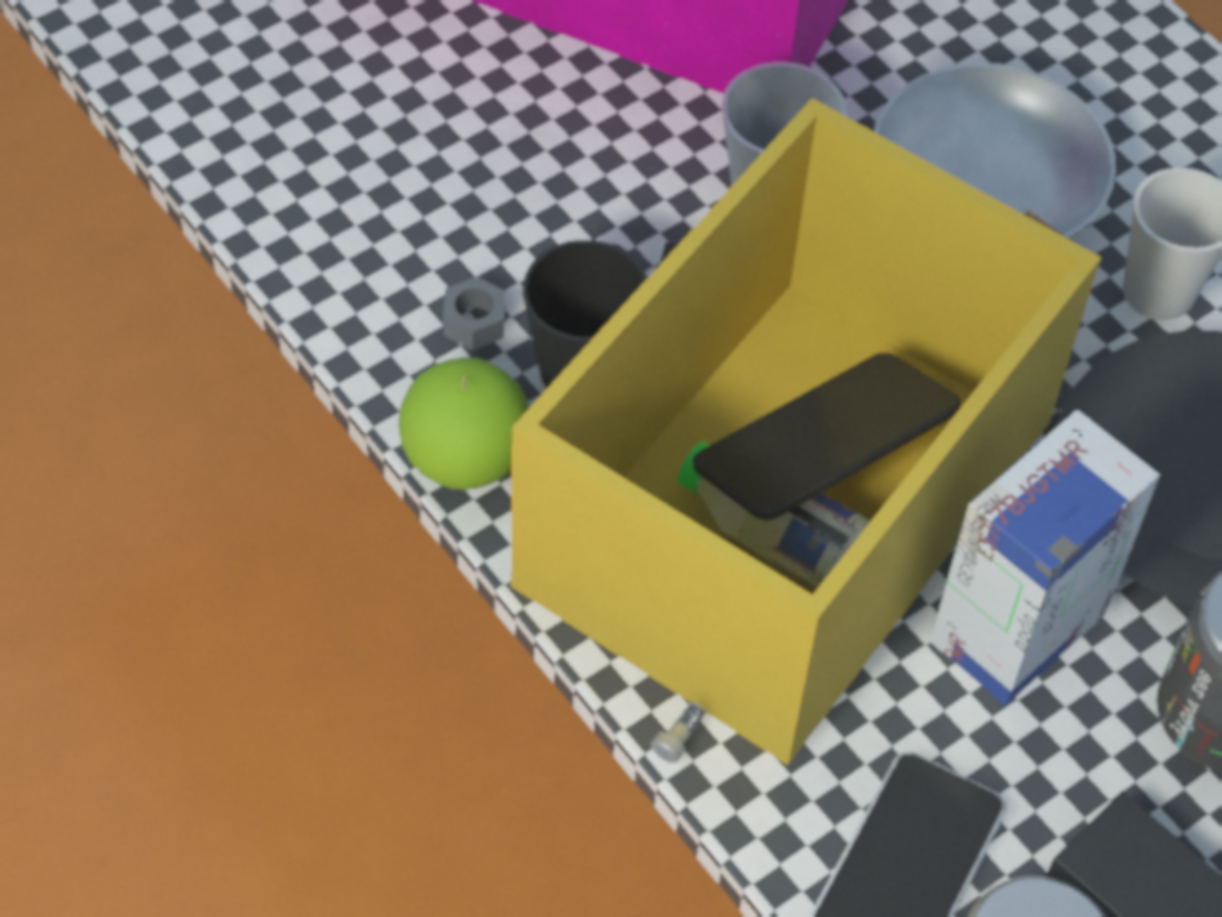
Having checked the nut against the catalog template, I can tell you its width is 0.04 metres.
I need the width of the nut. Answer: 0.04 metres
